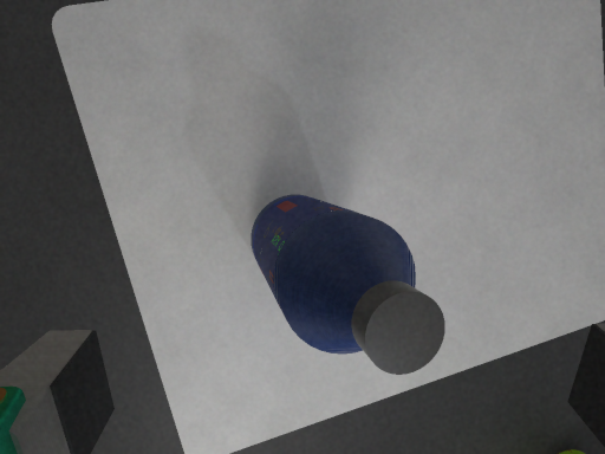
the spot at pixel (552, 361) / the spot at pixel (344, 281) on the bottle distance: 34cm
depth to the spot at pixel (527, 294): 37cm
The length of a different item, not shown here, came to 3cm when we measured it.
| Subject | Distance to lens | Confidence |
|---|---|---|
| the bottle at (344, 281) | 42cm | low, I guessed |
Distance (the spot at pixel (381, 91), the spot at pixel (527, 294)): 23cm
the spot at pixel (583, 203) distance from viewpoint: 37cm
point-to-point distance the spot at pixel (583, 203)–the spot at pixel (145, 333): 40cm
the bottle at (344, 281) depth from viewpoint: 16cm
